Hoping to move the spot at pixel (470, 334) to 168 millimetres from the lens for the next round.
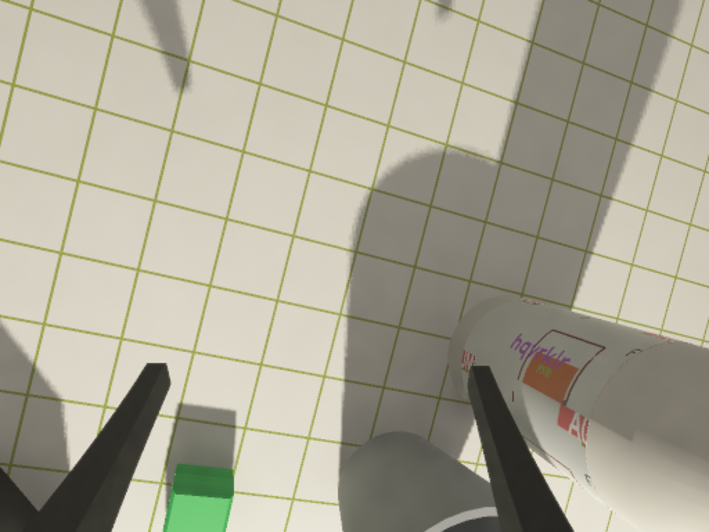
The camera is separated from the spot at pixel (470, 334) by 233 millimetres.
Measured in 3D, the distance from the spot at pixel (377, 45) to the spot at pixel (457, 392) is 166 millimetres.
